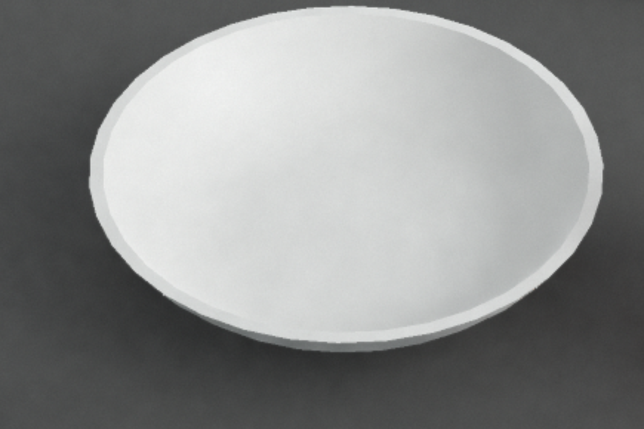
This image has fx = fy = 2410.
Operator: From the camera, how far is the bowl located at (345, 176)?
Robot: 55.6 centimetres
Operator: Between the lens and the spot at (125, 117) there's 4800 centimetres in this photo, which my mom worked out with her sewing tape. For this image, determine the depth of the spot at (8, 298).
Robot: 53.3 centimetres
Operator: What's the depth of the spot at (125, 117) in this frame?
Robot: It looks closer to 54.3 centimetres, so I'd double-check that 4800 centimetres.
